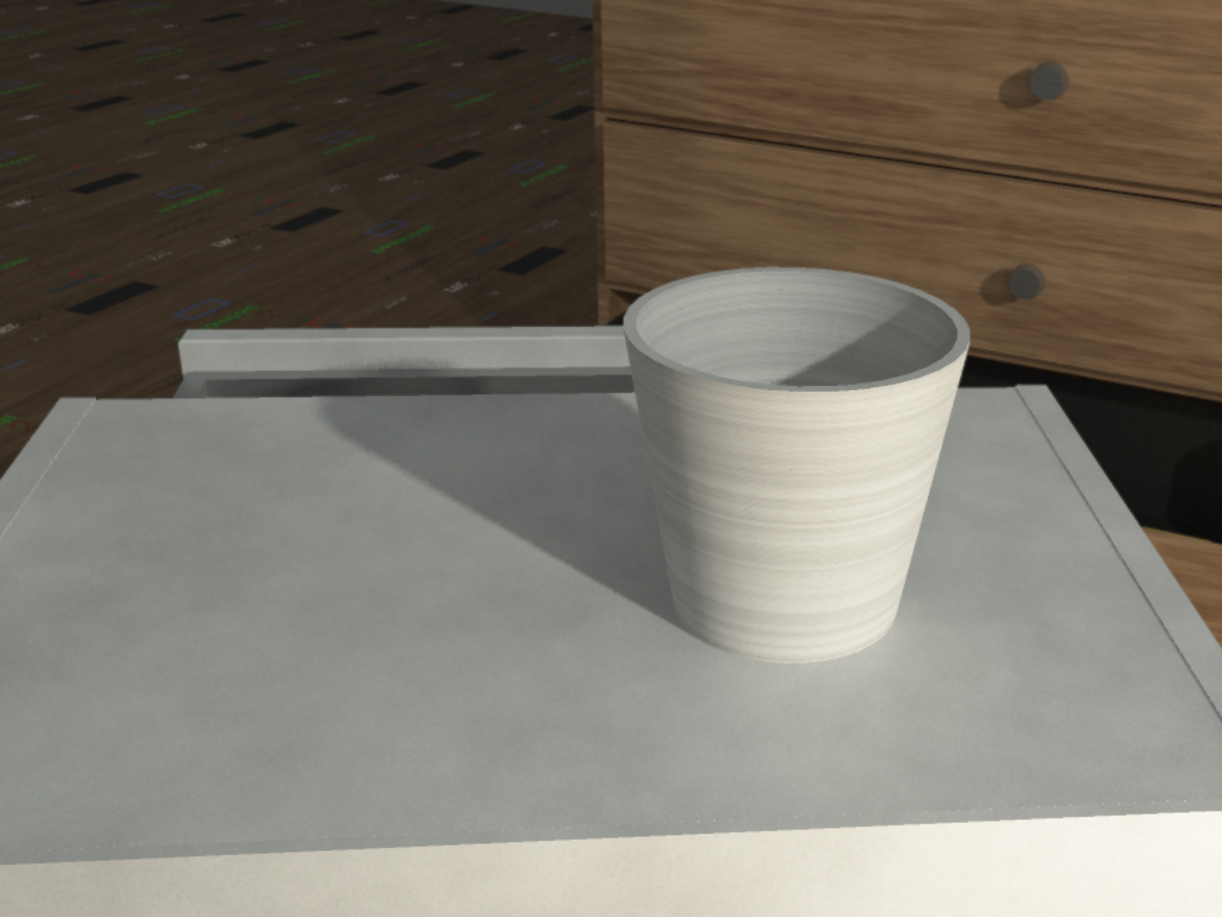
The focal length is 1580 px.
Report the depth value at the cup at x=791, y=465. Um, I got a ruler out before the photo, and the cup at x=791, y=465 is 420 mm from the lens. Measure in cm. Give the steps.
Depth ≈ 42.0 cm (your figure)
No estimate is needed, so the answer is 42.0 cm.
